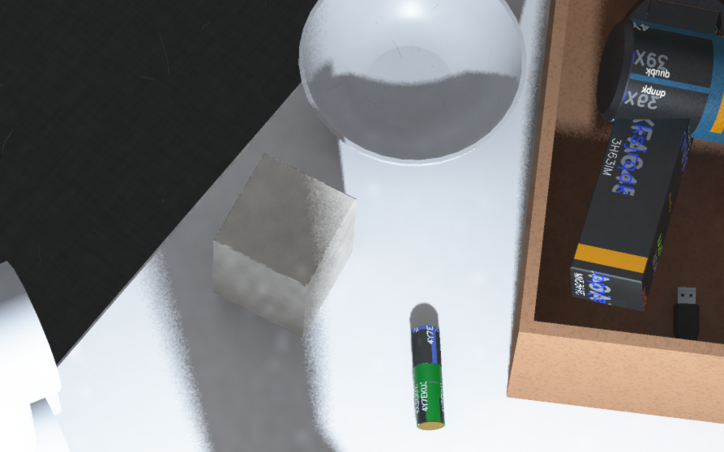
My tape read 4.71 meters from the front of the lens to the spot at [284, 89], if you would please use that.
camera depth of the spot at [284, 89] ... 4.71 meters.
